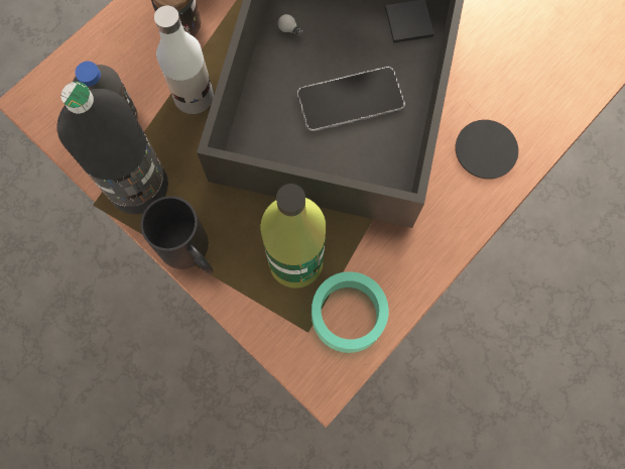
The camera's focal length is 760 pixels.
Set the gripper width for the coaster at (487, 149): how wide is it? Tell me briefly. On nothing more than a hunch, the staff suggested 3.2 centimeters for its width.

Just about 9 centimeters.

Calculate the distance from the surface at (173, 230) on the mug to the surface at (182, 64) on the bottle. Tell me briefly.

23.8 centimeters

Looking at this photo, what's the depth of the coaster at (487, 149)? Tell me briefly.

The camera is 110.9 centimeters from the coaster at (487, 149).

